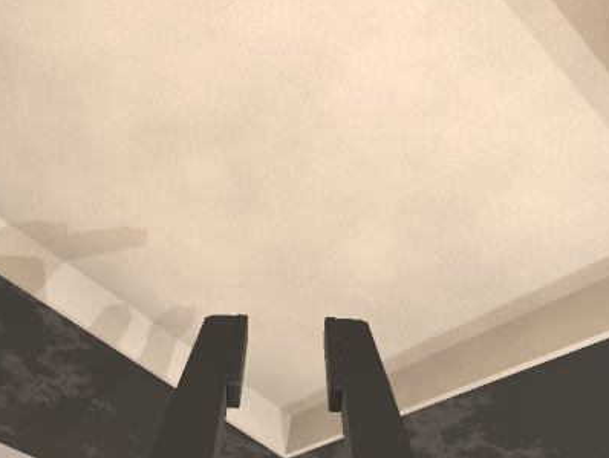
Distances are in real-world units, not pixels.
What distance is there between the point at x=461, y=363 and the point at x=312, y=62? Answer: 4.5 inches.
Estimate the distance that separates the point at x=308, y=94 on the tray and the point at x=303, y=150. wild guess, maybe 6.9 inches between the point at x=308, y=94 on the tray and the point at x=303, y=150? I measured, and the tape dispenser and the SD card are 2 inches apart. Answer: 0.7 inches.
